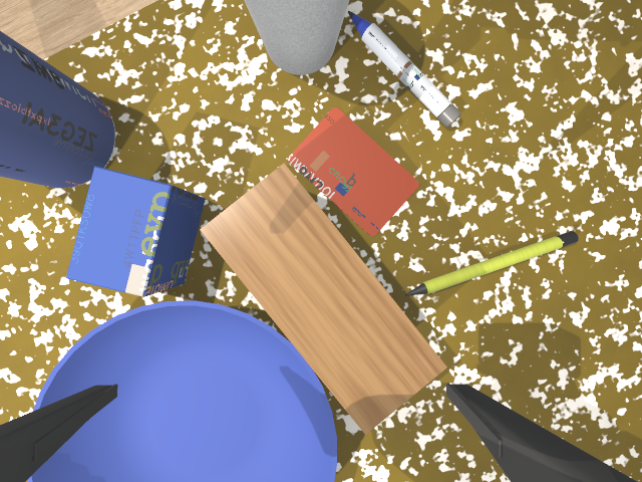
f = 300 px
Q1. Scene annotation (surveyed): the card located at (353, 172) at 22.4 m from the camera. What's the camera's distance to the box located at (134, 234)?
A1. 16.7 cm

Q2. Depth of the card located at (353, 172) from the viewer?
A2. That 22.4 m doesn't fit this picture. I'd estimate 22.4 cm.

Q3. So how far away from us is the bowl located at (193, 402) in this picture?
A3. 21.8 cm

